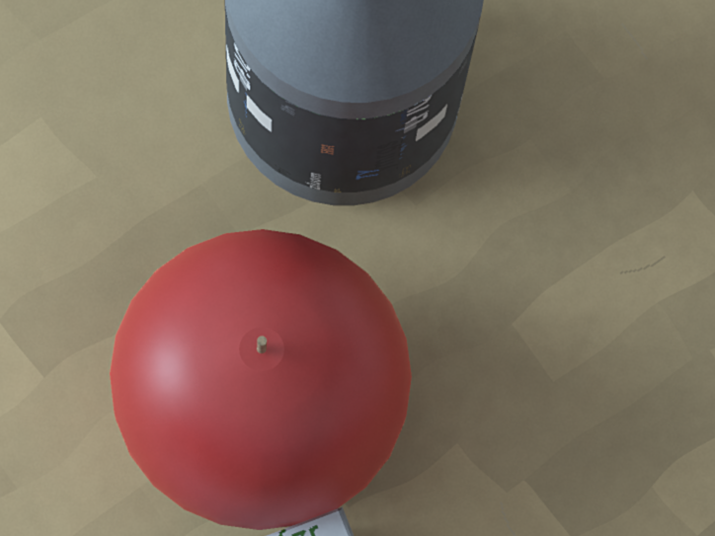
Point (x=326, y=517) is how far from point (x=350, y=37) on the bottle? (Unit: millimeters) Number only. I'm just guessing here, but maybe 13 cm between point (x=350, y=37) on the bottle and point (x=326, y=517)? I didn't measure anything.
139
